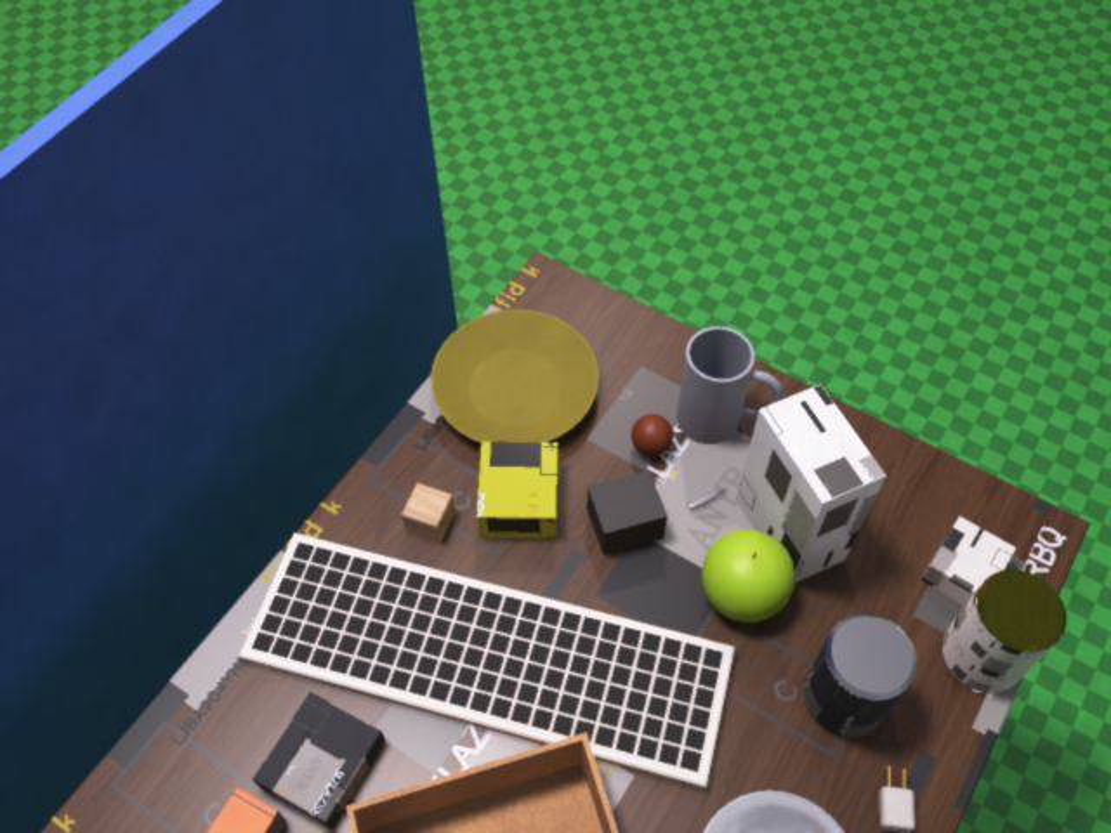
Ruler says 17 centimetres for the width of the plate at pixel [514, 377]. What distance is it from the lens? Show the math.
Physical size ≈ 17.0 cm (given)
Endpoints: (431, 375), (598, 375)
Size in pixels = 598 - 431 = 167 px
Focal length ≈ 1120 px
Depth = focal length × physical size / size in pixels = 1120 × 17.0 / 167 = 114.0 cm
